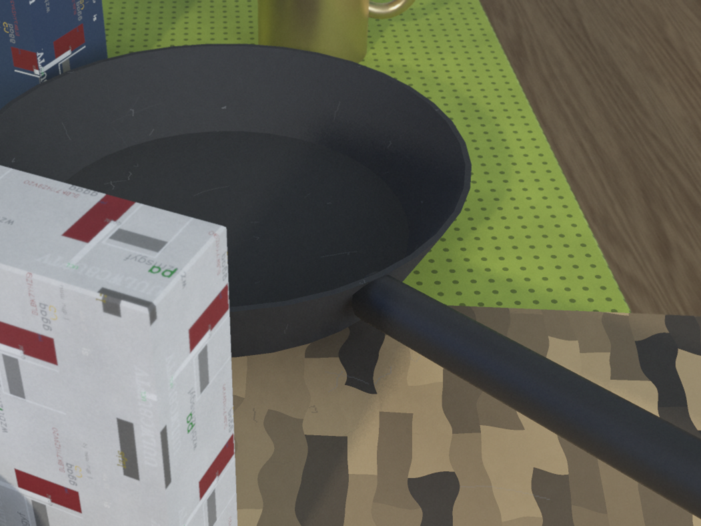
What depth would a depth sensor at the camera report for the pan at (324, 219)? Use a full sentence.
The z-distance from the camera to the pan at (324, 219) is 0.559 m.
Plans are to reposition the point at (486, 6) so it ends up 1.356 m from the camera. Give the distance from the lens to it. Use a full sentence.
The z-distance from the camera to the point at (486, 6) is 2.492 m.
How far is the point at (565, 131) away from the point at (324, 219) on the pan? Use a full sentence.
In the real scene, the point at (324, 219) on the pan and the point at (565, 131) are separated by 1.561 m, point to point.
